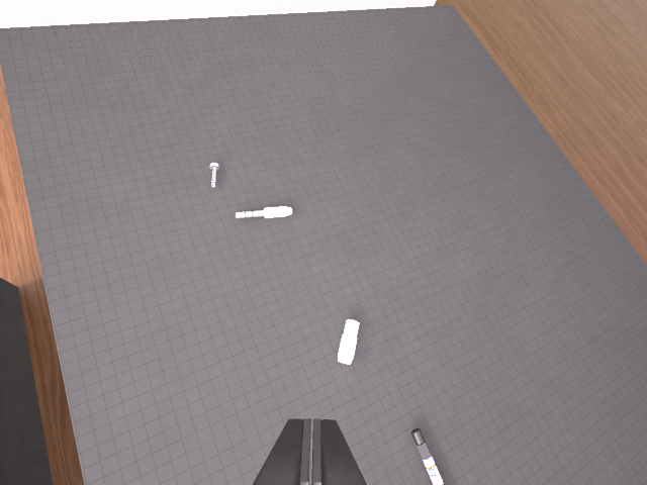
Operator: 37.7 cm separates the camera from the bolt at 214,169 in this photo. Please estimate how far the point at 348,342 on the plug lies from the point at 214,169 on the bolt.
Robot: I get 22.6 cm.
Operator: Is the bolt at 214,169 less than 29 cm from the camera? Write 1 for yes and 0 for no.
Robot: 0
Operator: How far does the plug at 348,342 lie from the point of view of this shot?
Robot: Depth: 33.1 cm.
